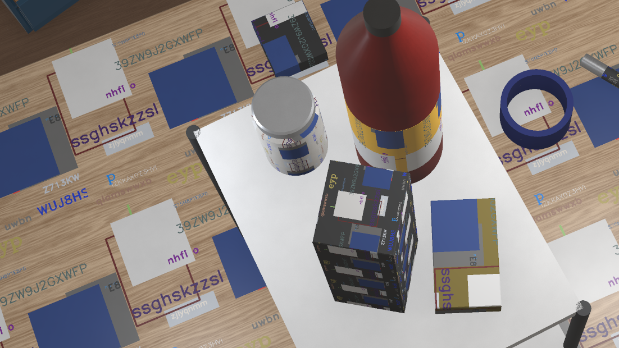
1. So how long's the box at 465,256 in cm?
Along its longest axis, the box at 465,256 measures 11 centimeters.
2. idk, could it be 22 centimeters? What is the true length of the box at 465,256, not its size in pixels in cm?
The true length of the box at 465,256, not its pixel size, is 11 centimeters.
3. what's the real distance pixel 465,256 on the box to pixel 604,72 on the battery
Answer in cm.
Between pixel 465,256 on the box and pixel 604,72 on the battery, the distance is 54 centimeters.
